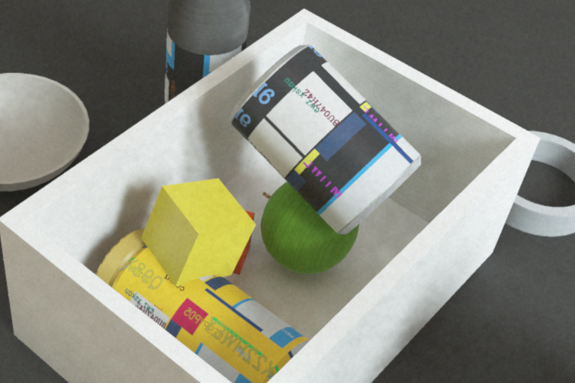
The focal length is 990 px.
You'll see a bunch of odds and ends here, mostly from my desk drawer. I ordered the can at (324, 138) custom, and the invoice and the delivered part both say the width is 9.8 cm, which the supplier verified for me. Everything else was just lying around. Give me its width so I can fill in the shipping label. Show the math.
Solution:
True size ~ 9.8 cm (your figure)
Answer: 9.8 cm
